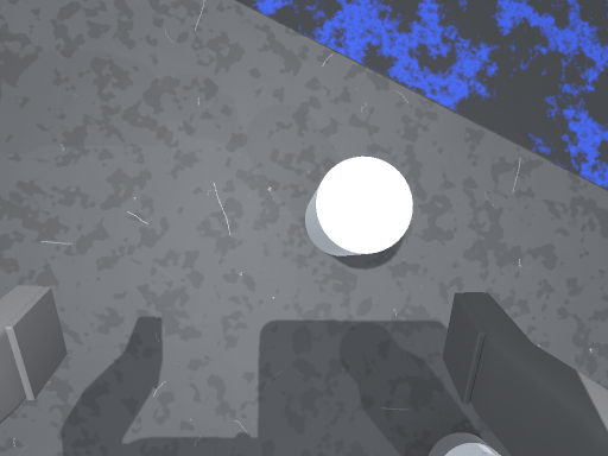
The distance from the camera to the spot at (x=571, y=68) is 114 centimeters.
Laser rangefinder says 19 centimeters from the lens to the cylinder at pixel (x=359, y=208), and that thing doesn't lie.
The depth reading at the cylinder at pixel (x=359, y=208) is 19 centimeters.
